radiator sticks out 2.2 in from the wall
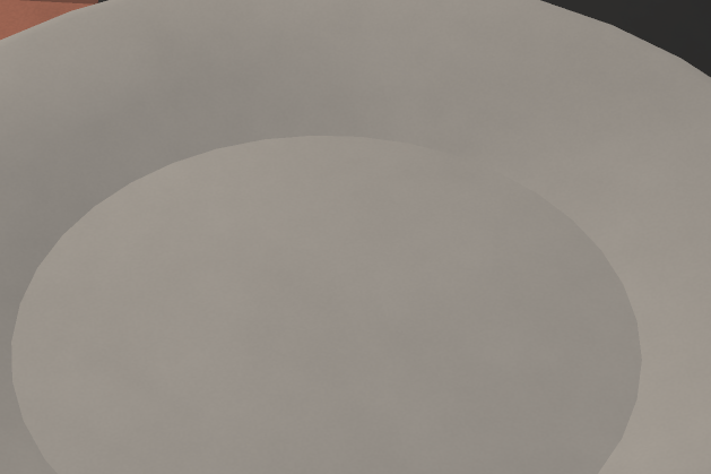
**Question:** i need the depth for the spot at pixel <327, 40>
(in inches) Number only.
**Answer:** 19.1

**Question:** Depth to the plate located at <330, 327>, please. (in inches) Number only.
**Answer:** 16.5

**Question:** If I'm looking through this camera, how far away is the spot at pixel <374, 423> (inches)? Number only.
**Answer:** 15.6

